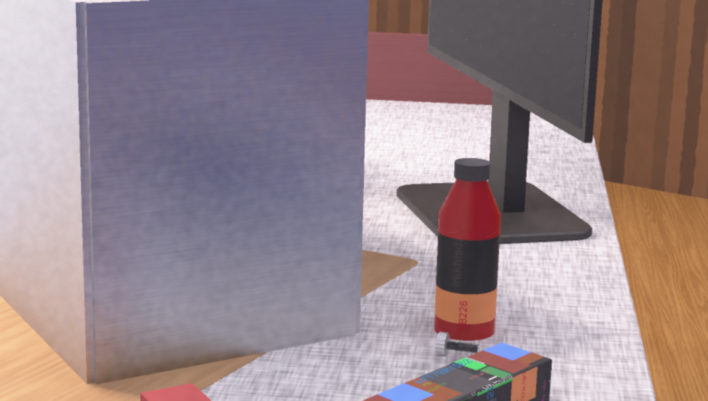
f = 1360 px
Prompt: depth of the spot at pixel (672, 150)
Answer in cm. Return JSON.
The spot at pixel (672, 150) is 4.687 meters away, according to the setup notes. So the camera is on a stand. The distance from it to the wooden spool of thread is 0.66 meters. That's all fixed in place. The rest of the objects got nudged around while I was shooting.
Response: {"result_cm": 468.7}

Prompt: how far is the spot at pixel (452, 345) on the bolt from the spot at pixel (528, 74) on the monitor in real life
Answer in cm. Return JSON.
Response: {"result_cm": 37.6}

